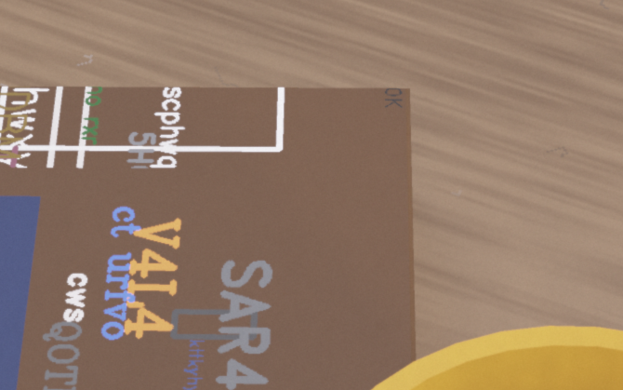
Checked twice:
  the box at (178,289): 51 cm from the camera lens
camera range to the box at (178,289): 51 cm
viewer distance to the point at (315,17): 61.7 cm
